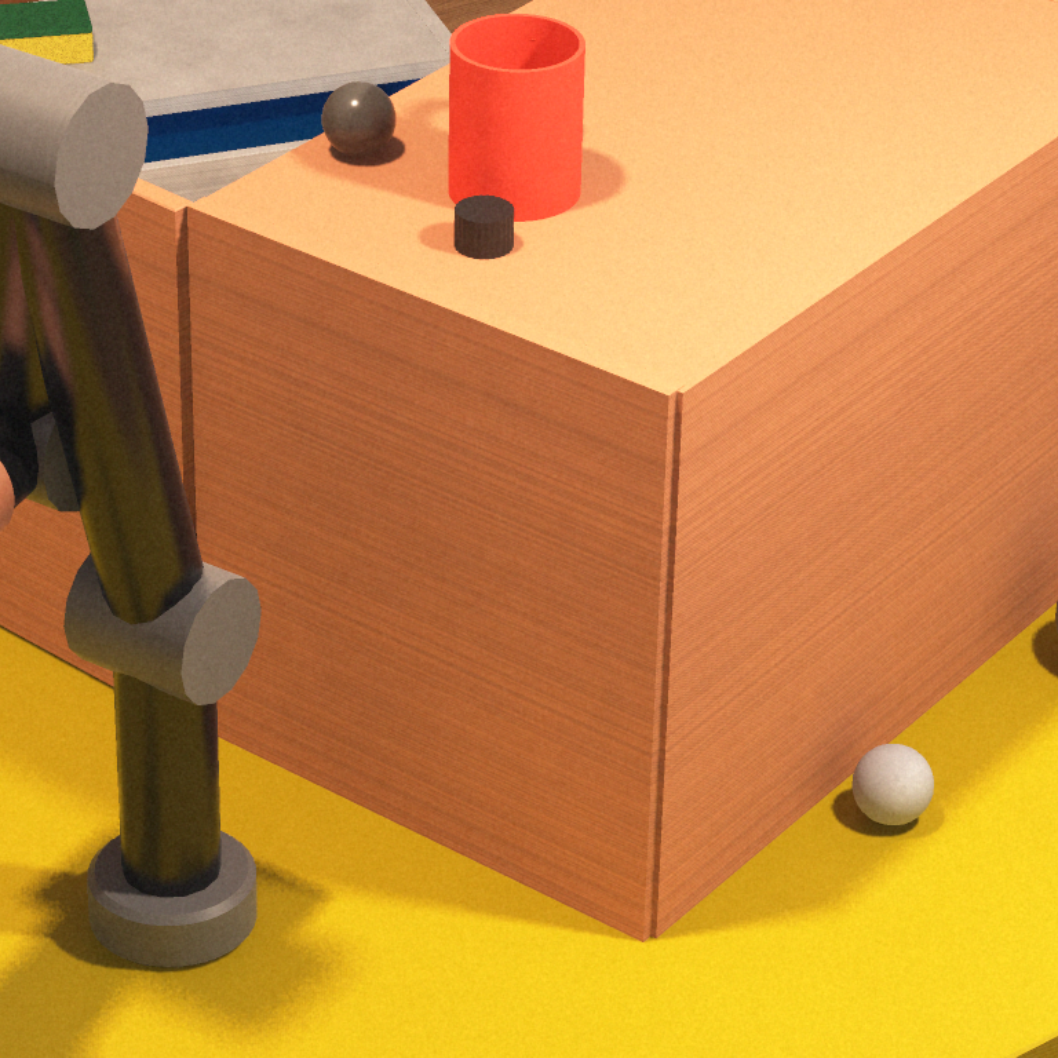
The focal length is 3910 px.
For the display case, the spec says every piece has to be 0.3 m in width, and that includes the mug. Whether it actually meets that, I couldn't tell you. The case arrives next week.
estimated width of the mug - 0.07 m
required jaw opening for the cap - 0.03 m
